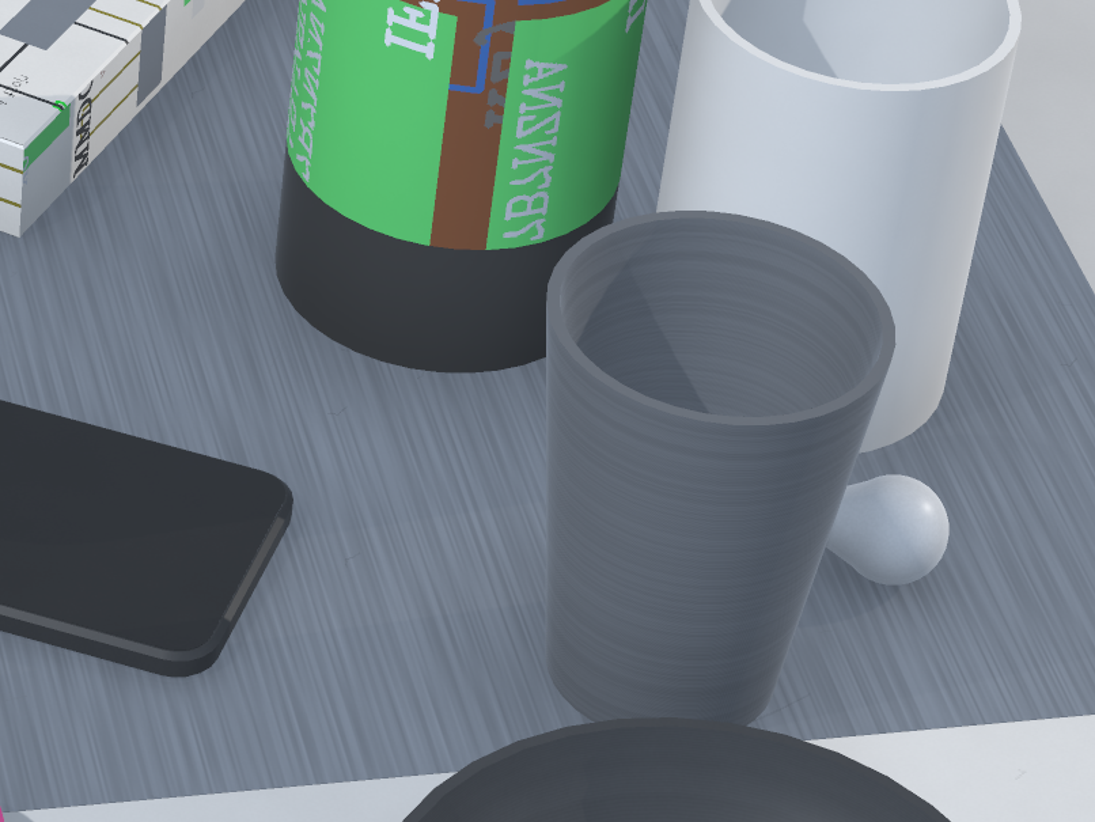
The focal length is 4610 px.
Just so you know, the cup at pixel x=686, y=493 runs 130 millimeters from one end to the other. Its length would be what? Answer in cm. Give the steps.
Real size = 13.0 cm, as given
So the length is 13.0 cm.
